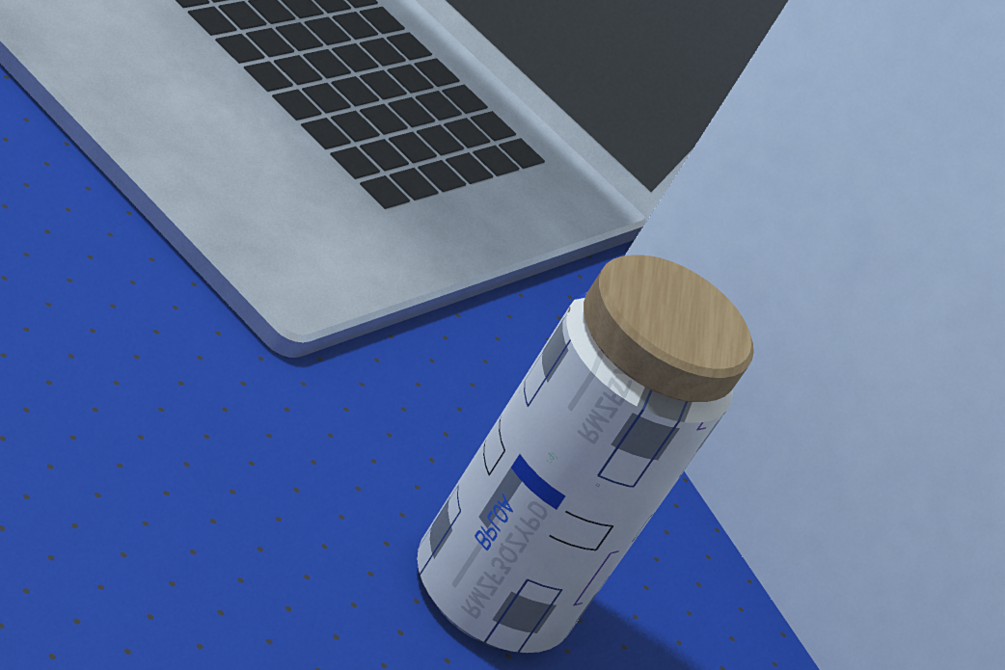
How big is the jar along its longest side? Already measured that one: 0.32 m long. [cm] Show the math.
Actual size = 32.0 cm (from the question)
There's nothing to calculate: the length is 32.0 cm.
